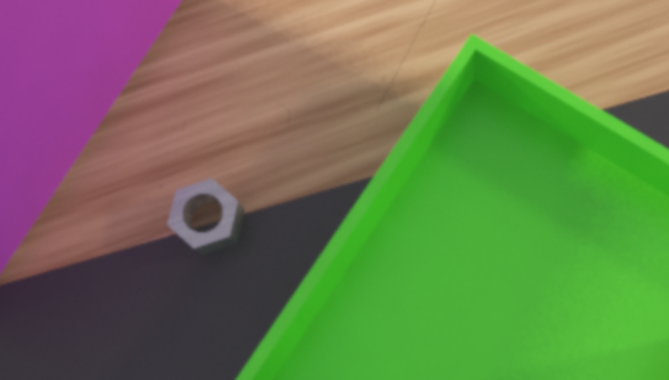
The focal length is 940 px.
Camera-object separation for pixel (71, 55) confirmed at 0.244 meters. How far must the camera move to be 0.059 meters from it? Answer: That would be 0.185 meters.
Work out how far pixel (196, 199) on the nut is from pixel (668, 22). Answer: The segment joining pixel (196, 199) on the nut and pixel (668, 22) has a length of 0.14 meters.
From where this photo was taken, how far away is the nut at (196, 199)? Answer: The range from the camera to the nut at (196, 199) is 0.256 meters.
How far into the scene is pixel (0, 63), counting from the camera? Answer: Along the camera's viewing axis, pixel (0, 63) is 0.221 meters out.
